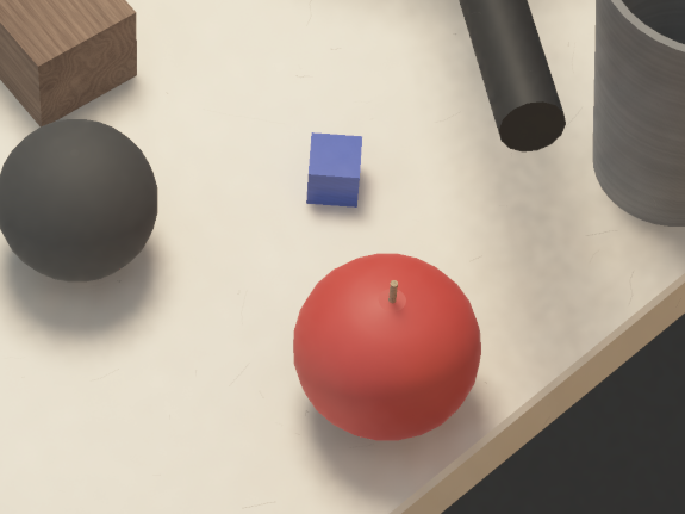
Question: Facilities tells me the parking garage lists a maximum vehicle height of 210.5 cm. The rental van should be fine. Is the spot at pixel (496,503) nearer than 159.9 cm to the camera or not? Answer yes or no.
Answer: No

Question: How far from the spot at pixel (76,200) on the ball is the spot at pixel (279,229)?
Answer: 9.1 cm

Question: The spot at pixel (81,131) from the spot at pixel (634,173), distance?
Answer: 19.5 cm

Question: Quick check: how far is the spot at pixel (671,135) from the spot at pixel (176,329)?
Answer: 18.4 cm

